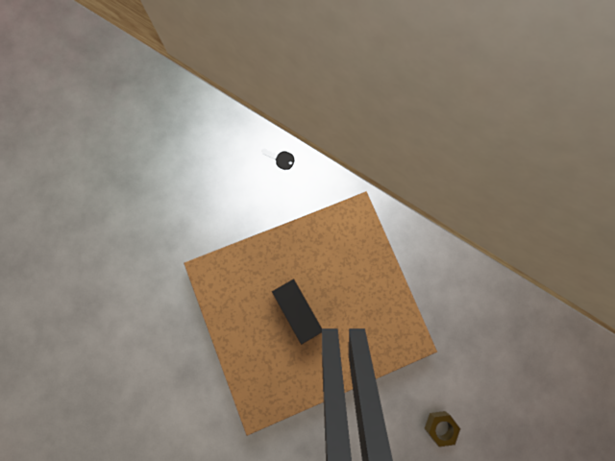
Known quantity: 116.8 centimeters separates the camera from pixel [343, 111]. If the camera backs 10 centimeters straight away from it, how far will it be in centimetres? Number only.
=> 126.8
